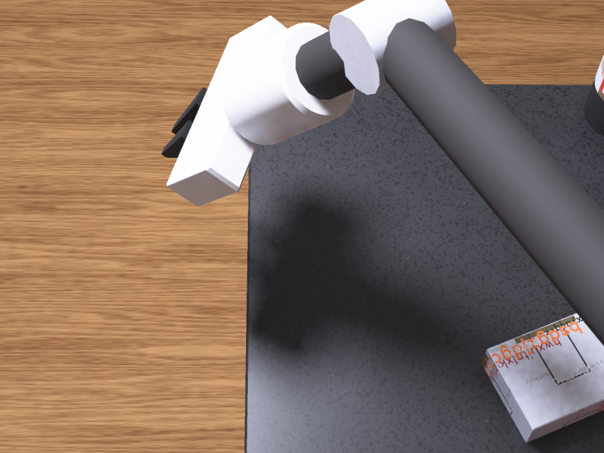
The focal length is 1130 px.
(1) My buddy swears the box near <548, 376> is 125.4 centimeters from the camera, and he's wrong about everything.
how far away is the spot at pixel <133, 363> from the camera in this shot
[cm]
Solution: 189.3
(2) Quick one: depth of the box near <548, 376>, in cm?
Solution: 85
